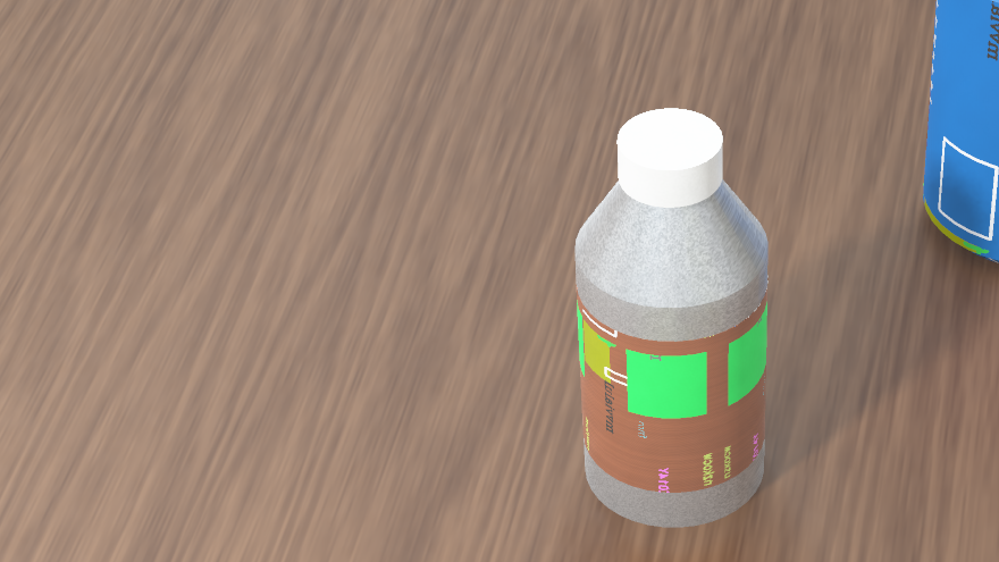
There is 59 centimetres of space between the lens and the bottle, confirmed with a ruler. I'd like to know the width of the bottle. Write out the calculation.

Depth: about 59.0 cm (given)
Edge pixels: (578, 318), (766, 318)
Span in the image = 766 - 578 = 188 px
Focal length: about 2570 px
True span = depth * span in the image / focal length = 59.0 * 188 / 2570 = 4.3 cm
